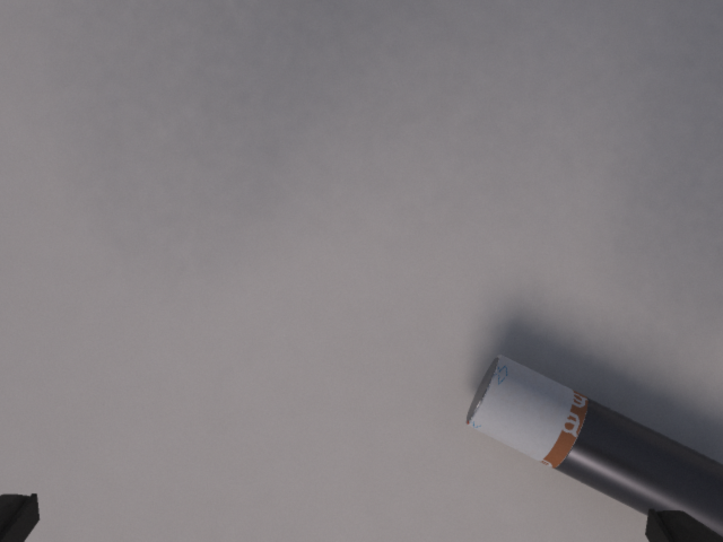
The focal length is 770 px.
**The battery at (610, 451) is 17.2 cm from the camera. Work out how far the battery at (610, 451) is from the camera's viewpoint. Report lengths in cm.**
17.2 cm

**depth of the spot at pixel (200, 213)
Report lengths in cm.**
20.1 cm

